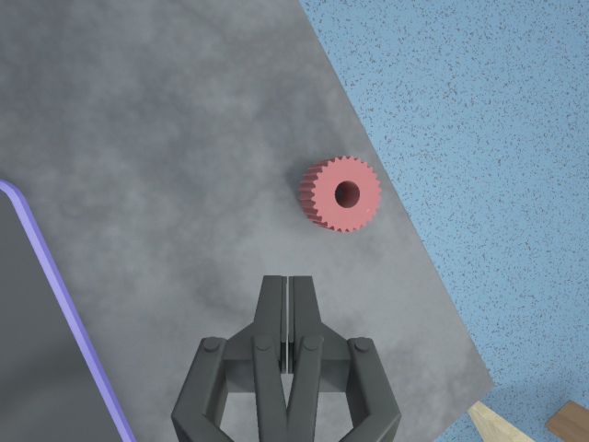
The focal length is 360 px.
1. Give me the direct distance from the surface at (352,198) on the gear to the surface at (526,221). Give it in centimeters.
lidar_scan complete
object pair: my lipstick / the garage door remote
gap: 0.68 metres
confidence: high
144
